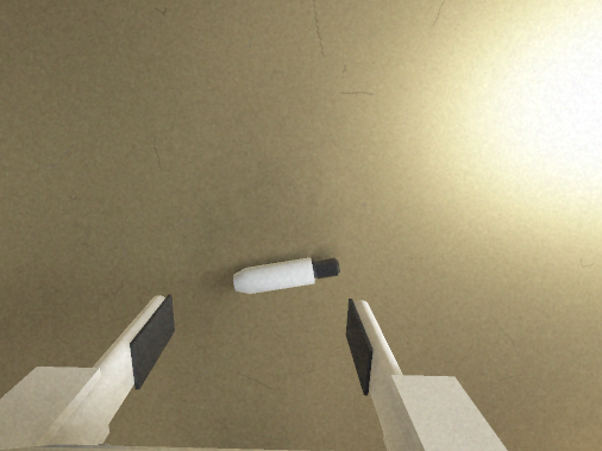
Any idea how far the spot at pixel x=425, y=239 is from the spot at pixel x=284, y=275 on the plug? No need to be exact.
8 centimeters
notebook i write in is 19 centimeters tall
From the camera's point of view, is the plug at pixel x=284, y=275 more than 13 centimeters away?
yes
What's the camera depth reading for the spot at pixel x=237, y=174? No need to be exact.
17 centimeters
